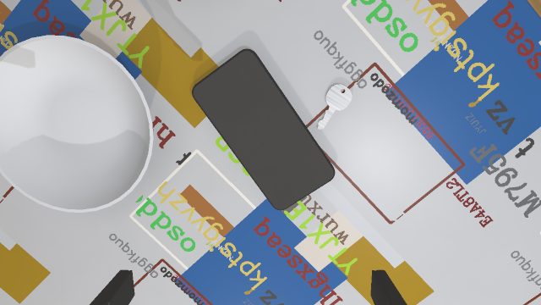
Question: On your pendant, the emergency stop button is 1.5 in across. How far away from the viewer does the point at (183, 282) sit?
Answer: Around 15.1 in

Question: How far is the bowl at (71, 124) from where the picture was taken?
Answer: Around 13.6 in

